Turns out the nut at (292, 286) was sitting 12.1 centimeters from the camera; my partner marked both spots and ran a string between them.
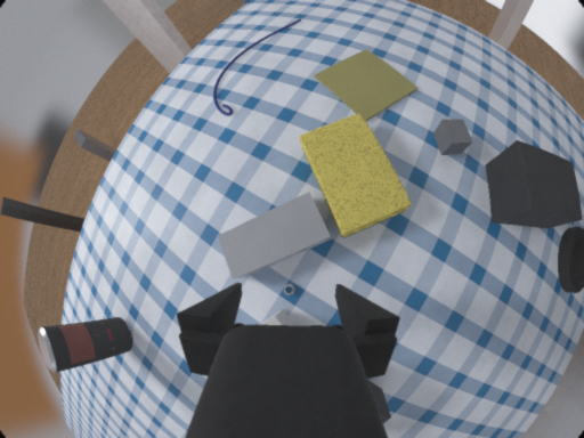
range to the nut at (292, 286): 12.1 centimeters.
